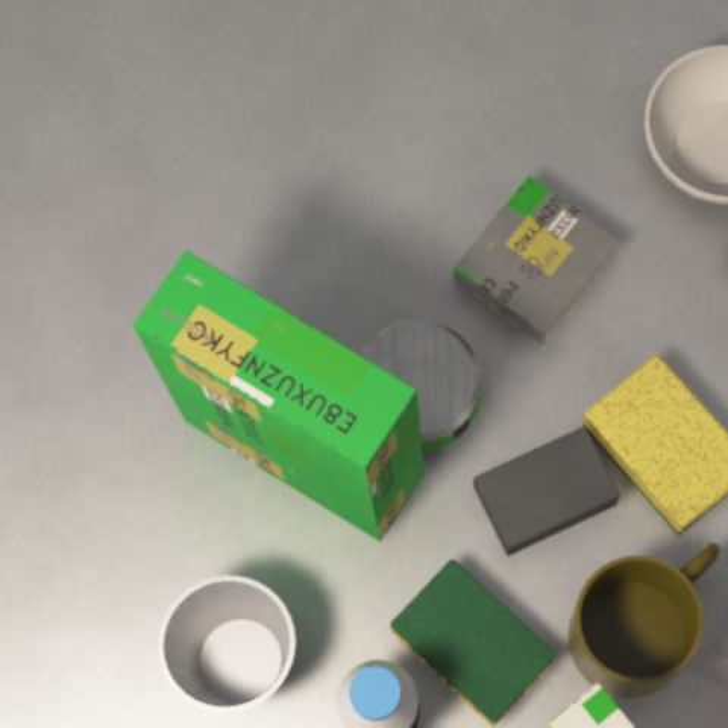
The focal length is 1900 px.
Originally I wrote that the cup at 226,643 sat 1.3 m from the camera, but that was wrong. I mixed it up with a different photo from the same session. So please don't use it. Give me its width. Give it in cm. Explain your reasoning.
Distance from the camera ≈ 116.4 cm
Edges: (177, 693), (275, 595)
Size in the image = √((275 − 177)² + (693 − 595)²) = 139 px
Real size = distance from the camera × size in the image / focal length = 116.4 × 139 / 1900 = 8.5 cm
